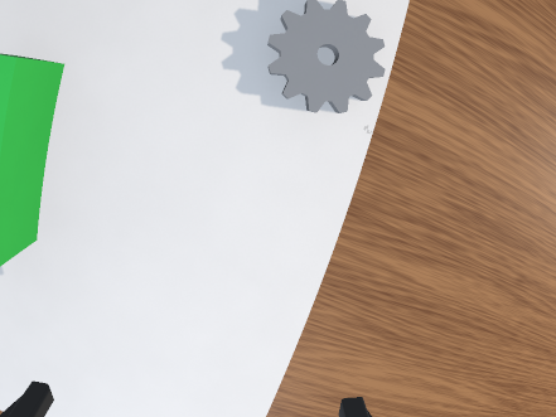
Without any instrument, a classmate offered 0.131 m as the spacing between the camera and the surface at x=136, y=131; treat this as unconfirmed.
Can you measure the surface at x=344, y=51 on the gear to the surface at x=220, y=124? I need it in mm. 53
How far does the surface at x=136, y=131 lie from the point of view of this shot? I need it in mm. 142
